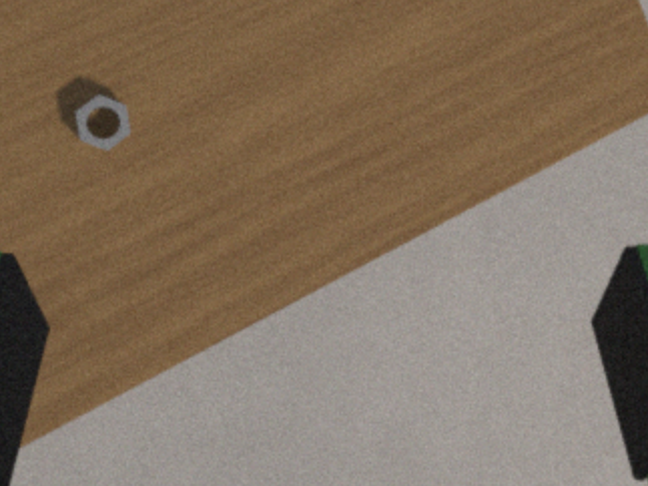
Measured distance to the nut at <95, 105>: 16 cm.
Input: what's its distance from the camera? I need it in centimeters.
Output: The range from the camera to the nut at <95, 105> is 16 cm.
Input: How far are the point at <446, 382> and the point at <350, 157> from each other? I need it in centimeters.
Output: The segment joining the point at <446, 382> and the point at <350, 157> has a length of 5.9 cm.
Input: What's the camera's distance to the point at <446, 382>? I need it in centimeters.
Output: The camera is separated from the point at <446, 382> by 19.4 cm.
